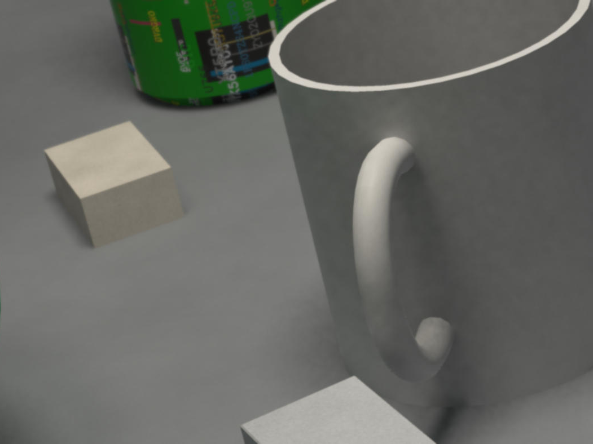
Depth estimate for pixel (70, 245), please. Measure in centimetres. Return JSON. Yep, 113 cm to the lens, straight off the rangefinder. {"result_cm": 113}
